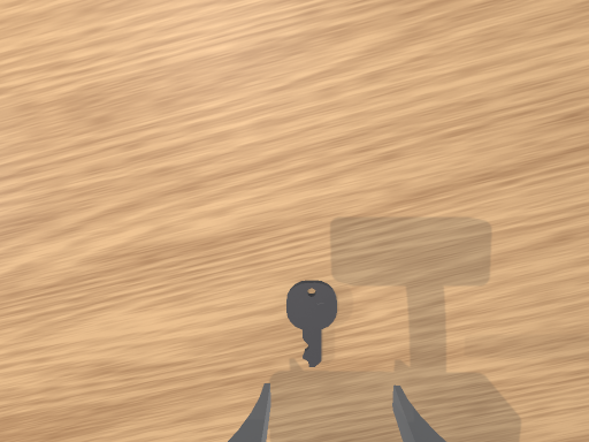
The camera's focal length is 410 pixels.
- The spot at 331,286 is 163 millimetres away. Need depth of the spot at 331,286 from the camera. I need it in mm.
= 163
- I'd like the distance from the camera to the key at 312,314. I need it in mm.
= 162
